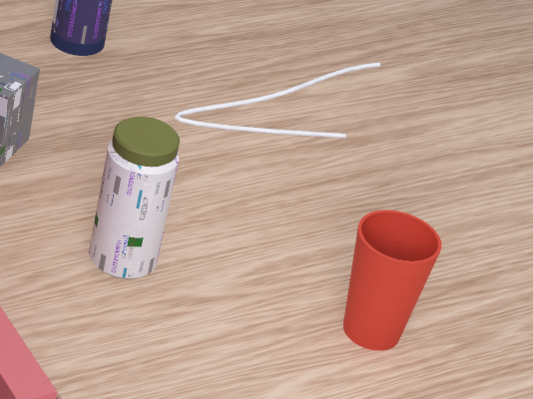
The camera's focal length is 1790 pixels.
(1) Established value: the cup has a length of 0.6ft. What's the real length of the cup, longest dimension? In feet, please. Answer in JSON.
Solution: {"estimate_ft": 0.6}
